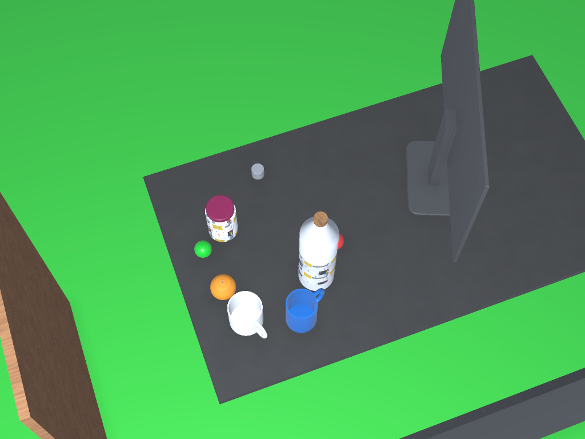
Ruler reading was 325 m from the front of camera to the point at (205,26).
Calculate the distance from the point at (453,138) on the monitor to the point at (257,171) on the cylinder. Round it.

roughly 51 cm

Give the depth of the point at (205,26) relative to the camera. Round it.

325 m can't be right. It looks like about 325 cm.

